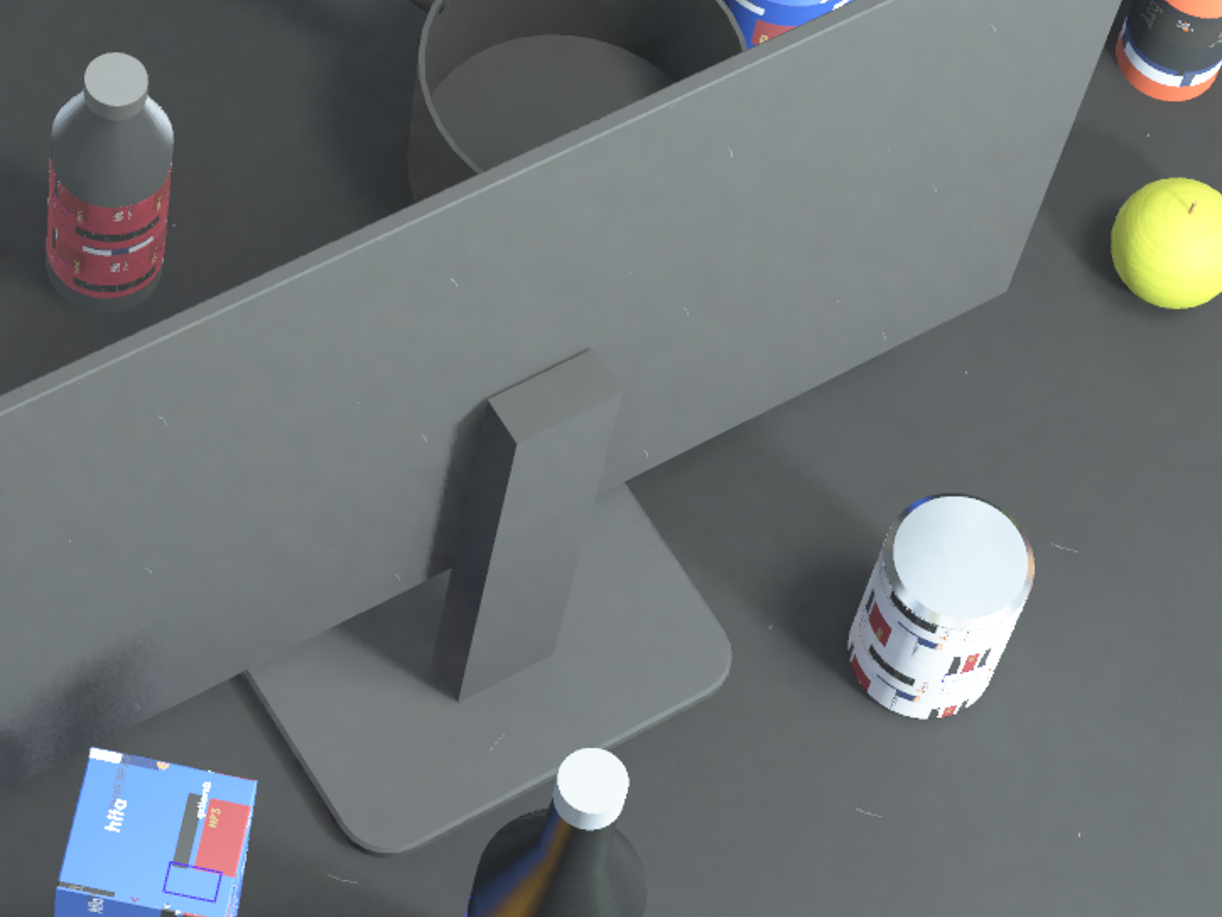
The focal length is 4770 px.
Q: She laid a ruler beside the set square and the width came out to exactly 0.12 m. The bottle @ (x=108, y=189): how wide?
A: About 0.06 m.
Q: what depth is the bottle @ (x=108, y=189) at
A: About 2.3 m.
